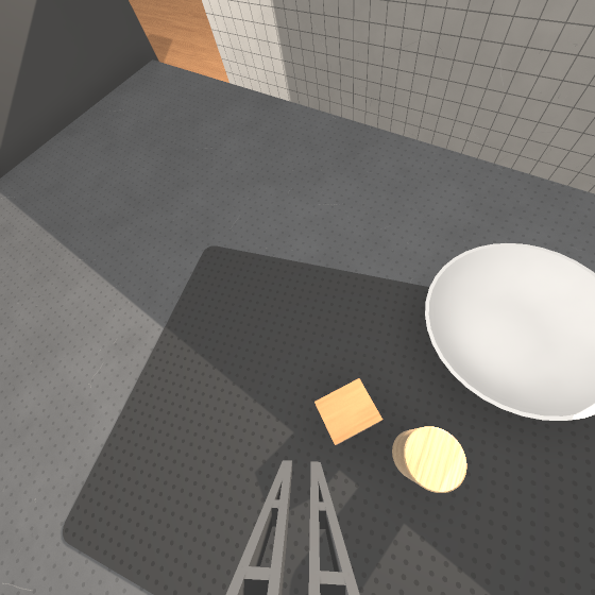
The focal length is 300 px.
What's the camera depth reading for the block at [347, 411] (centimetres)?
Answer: 22.8 cm
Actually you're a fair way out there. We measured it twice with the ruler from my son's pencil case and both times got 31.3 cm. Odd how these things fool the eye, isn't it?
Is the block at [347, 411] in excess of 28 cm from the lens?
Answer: yep
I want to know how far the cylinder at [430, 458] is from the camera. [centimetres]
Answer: 25.8 cm
